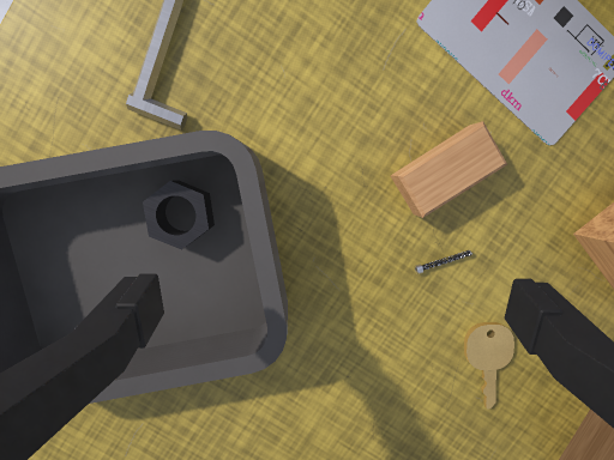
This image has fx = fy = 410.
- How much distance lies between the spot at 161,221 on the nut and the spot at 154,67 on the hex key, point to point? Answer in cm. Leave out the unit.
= 6.6
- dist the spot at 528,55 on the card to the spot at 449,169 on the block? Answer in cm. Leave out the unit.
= 6.7
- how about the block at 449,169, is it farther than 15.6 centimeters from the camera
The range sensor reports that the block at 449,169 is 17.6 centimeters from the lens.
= Yes.
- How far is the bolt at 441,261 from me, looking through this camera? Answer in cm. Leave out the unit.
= 19.5
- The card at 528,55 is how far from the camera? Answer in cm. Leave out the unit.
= 18.7
